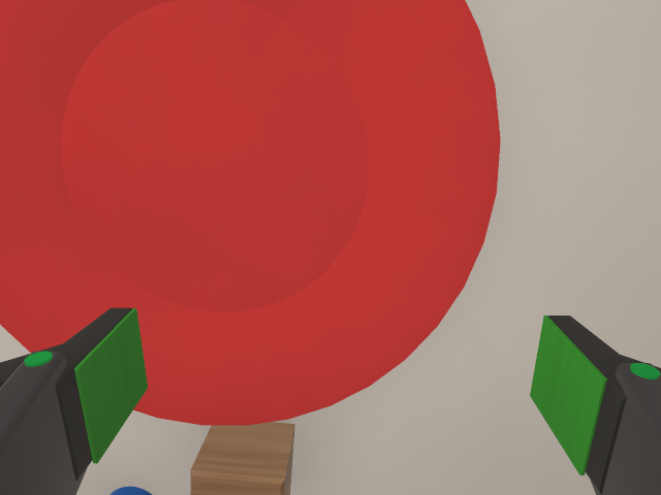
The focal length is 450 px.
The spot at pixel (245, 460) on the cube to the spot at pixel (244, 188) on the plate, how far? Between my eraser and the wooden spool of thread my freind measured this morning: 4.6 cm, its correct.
11 cm
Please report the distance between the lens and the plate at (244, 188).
18 cm
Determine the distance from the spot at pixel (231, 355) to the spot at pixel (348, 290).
6 cm
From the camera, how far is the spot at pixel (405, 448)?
21 cm
